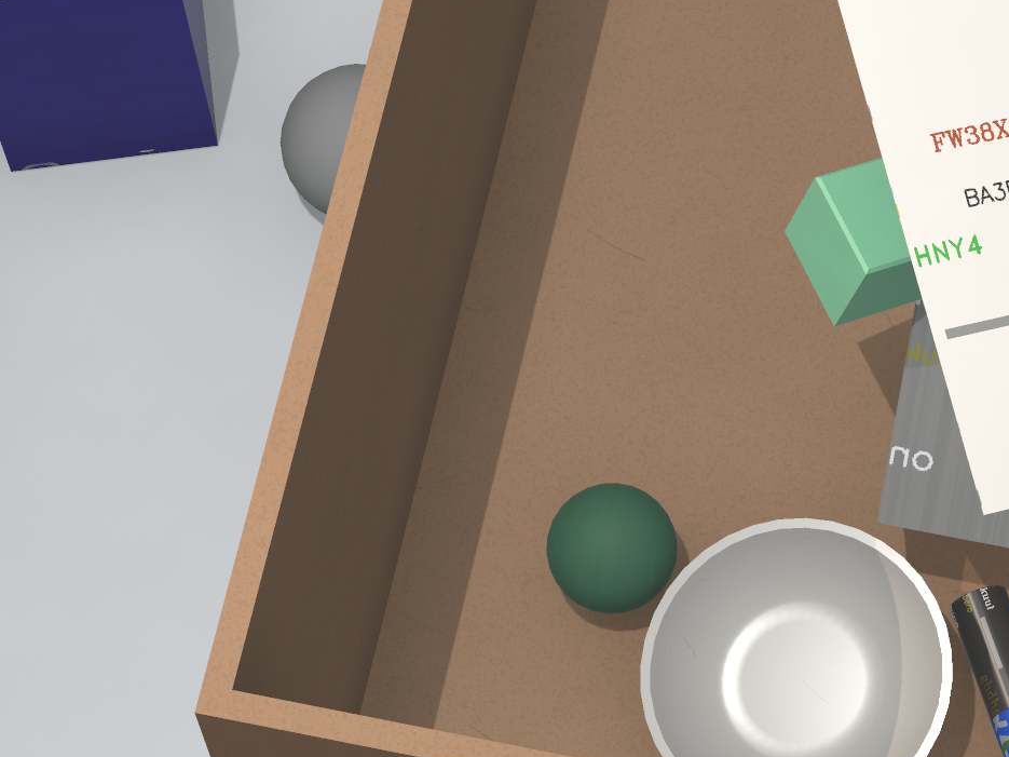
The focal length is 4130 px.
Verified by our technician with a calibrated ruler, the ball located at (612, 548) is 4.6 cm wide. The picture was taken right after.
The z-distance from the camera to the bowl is 147.7 cm.
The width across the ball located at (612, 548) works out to 4.6 cm.
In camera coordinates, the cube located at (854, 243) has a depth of 137.6 cm.
